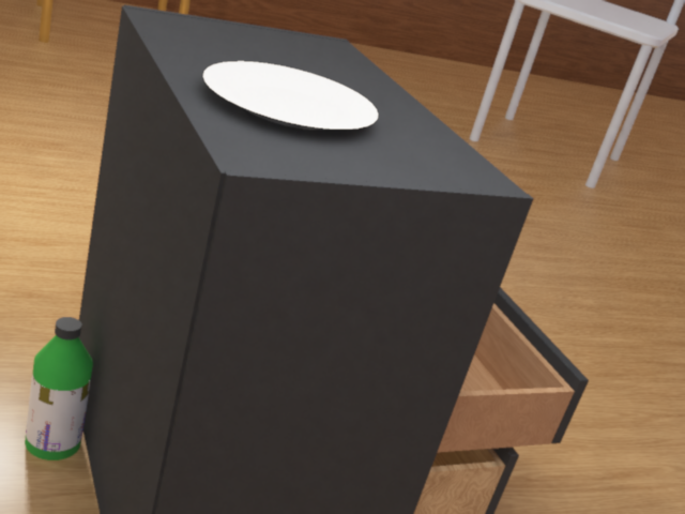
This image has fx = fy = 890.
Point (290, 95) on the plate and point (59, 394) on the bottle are 47 cm apart.
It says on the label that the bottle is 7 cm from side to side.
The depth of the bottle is 110 cm.
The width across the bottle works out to 7 cm.
